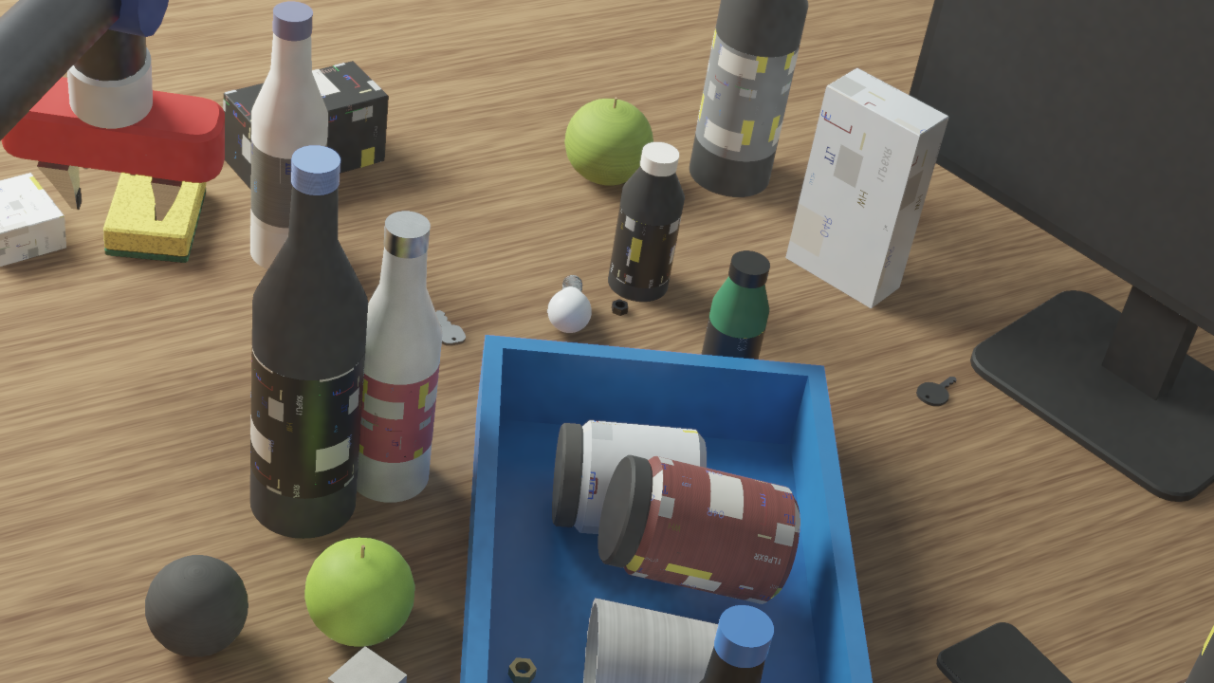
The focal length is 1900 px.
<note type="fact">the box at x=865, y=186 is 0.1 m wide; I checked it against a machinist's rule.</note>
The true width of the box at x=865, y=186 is 0.1 m.
